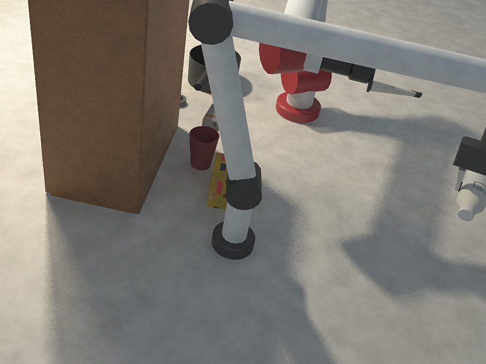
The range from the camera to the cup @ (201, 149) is 1448 mm.
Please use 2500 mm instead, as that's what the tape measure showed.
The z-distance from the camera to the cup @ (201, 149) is 2500 mm.
